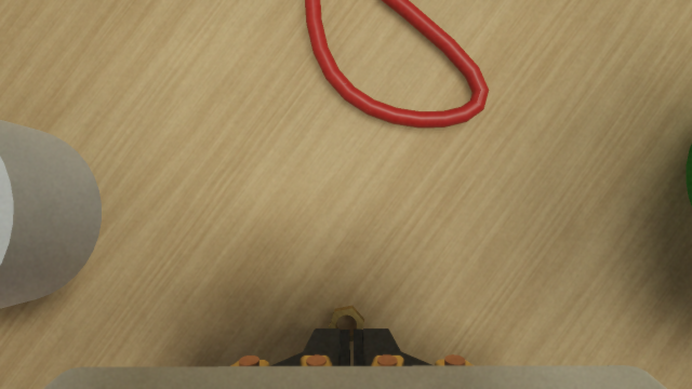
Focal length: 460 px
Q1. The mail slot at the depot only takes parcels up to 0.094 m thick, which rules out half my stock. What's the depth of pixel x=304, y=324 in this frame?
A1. The camera is 0.145 m from pixel x=304, y=324.

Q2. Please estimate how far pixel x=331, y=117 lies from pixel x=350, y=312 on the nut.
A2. About 0.061 m apart.

